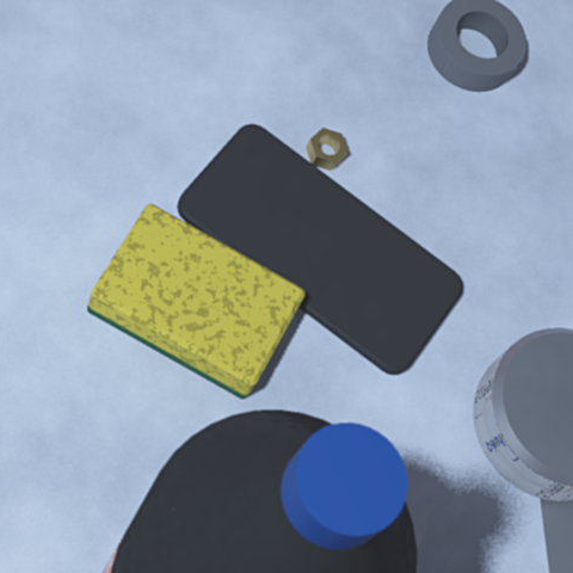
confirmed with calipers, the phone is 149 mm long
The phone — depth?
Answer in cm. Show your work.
True span = 14.9 cm (your figure)
Opposite edges: (208, 163), (434, 332)
Span in the image = √((434 − 208)² + (332 − 163)²) = 282 px
Focal length ≈ 1370 px
Depth = focal length × true span ÷ span in the image = 1370 × 14.9 ÷ 282 = 72.4 cm
